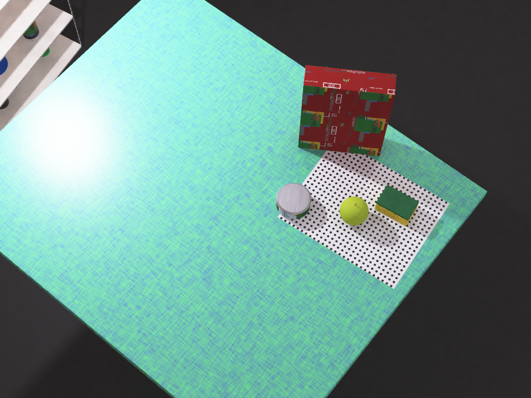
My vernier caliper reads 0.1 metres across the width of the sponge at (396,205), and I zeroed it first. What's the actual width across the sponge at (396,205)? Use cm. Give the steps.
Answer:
Real span ~ 10.0 cm (your figure)
No estimate is needed, so the answer is 10.0 cm.
